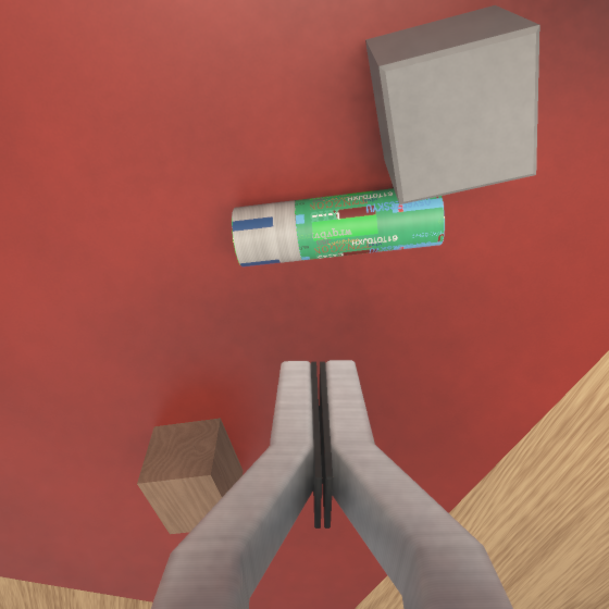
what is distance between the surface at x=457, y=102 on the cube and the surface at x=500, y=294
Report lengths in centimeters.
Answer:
10.2 centimetres
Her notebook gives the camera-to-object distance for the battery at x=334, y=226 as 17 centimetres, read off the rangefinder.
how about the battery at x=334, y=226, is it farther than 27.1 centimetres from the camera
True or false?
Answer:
false
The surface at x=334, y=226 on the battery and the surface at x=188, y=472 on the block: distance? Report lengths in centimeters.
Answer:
13.5 centimetres
